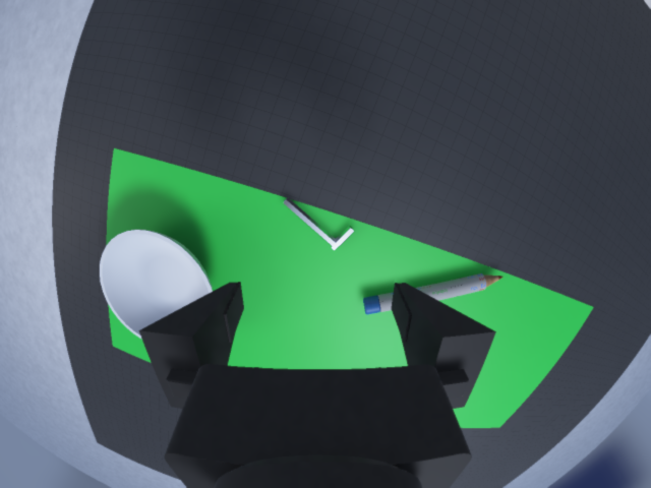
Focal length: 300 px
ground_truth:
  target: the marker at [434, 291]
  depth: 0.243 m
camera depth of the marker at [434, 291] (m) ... 0.243
